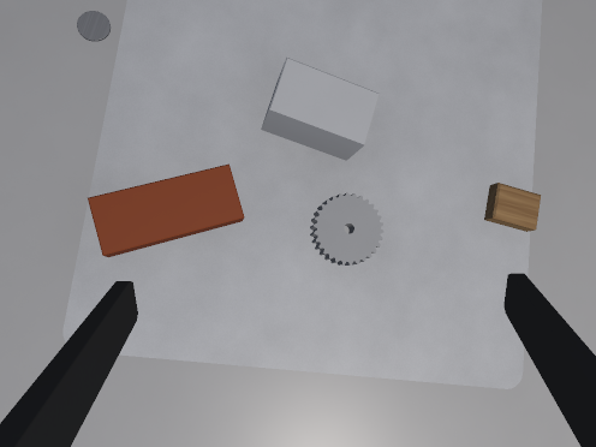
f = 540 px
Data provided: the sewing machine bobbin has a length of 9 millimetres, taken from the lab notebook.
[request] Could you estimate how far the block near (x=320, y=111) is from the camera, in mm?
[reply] 302
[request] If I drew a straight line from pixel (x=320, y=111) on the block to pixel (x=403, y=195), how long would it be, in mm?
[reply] 86
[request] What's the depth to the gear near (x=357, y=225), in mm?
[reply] 328
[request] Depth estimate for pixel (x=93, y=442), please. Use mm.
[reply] 301
